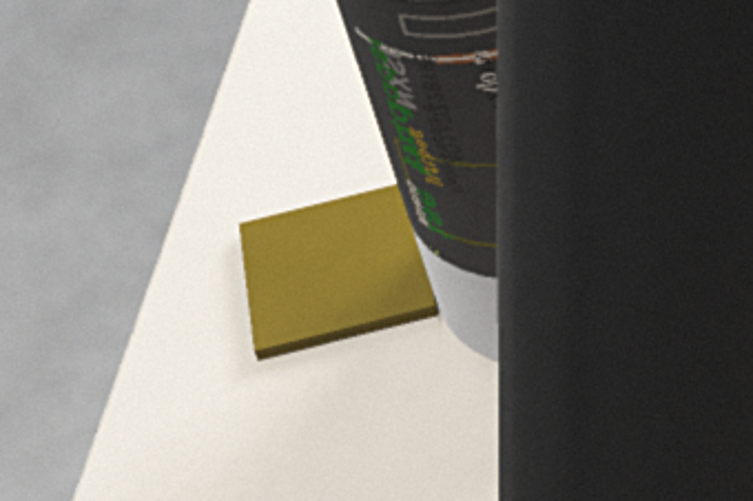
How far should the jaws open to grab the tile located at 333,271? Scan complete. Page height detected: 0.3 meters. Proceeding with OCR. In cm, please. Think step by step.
Distance ≈ 164.2 cm
Opposite edges: (246, 292), (416, 249)
Apparent size = √((416 − 246)² + (292 − 249)²) = 175 px
Focal length ≈ 5340 px
Actual size = distance × apparent size ÷ focal length = 164.2 × 175 ÷ 5340 = 5.4 cm
